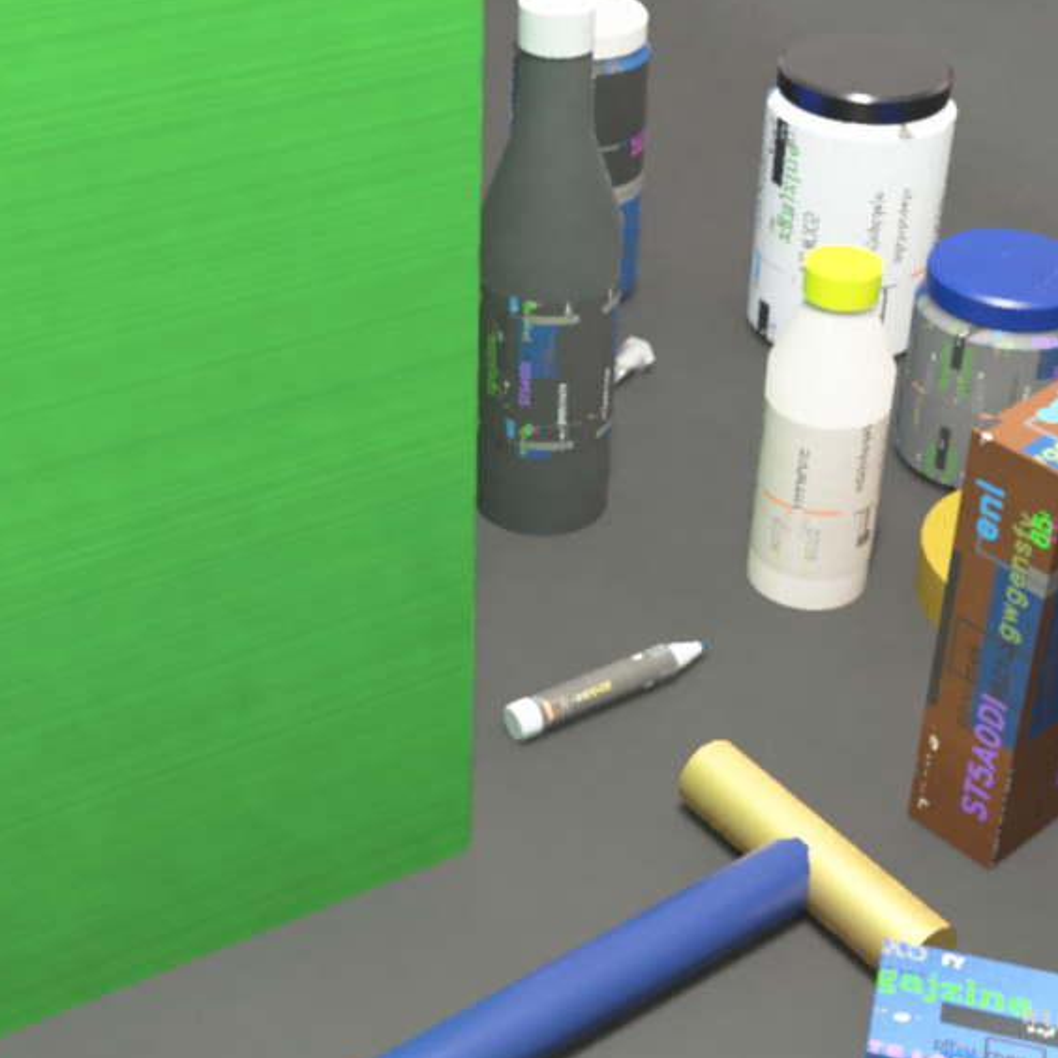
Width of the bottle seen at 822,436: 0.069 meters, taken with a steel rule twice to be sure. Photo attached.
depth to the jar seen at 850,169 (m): 1.322
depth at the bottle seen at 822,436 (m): 1.108
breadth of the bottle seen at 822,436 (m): 0.069
